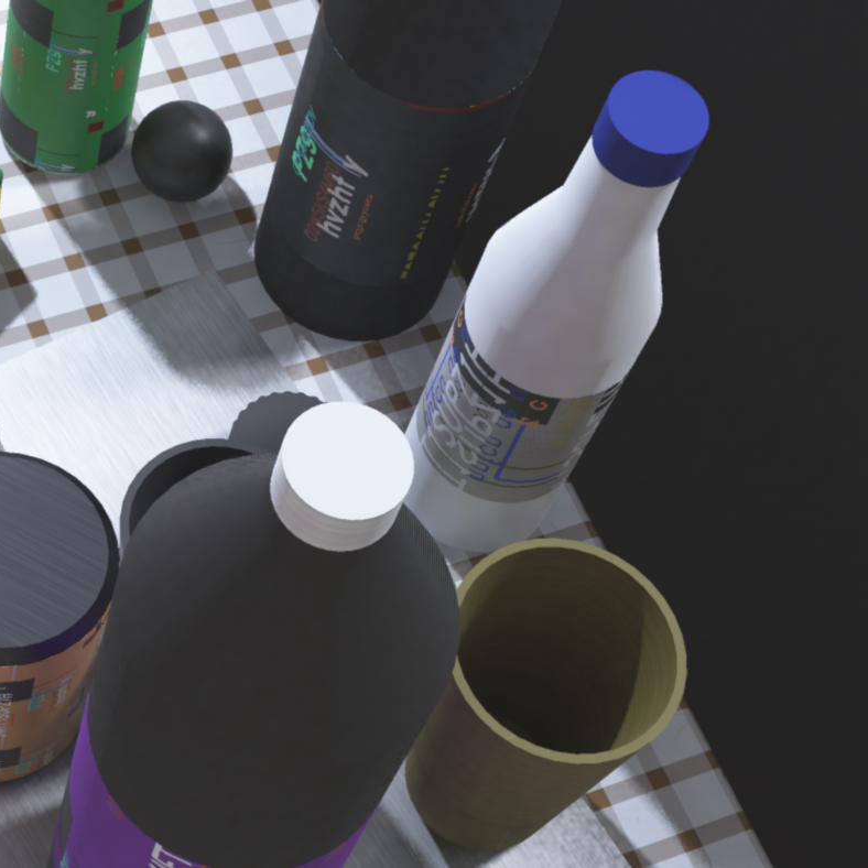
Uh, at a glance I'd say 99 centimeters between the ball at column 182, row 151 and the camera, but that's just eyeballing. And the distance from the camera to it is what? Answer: 90.8 centimeters
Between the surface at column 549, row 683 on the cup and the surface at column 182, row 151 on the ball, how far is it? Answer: 24.8 centimeters
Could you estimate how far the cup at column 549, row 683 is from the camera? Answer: 81.3 centimeters
